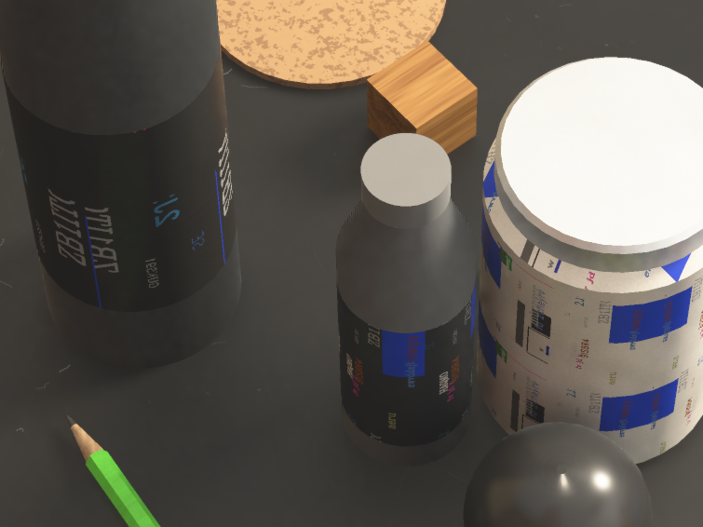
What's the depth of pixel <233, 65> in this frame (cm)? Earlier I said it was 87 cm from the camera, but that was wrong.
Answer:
115.5 cm
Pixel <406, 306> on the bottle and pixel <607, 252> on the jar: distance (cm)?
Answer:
7.4 cm
